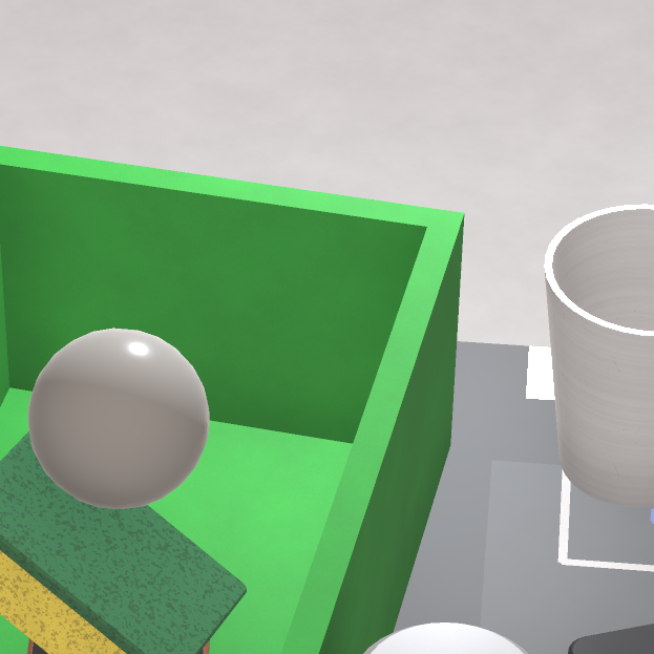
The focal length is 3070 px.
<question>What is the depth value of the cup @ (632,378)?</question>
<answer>roughly 118.7 centimeters</answer>
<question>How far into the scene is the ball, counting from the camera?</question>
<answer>roughly 109.8 centimeters</answer>
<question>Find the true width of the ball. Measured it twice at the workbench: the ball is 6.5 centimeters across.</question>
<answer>6.5 centimeters</answer>
